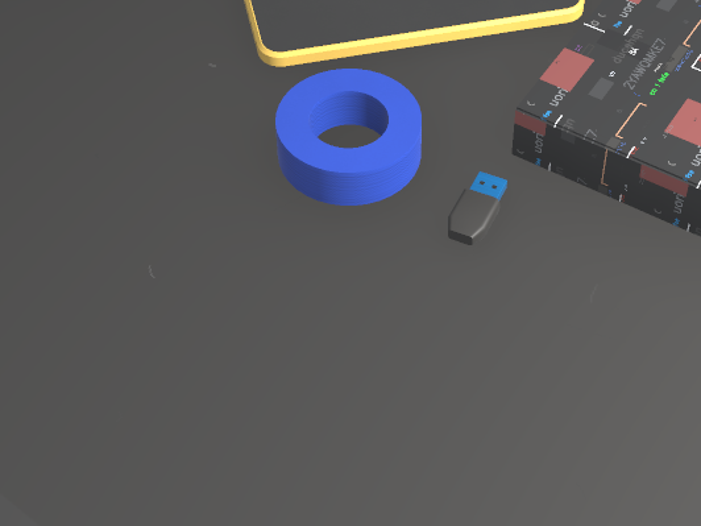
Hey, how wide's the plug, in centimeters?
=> roughly 1.6 centimetres
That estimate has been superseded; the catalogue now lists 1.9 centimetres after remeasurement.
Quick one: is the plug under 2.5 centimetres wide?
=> Yes
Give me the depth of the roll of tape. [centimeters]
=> 74.5 centimetres from the camera.
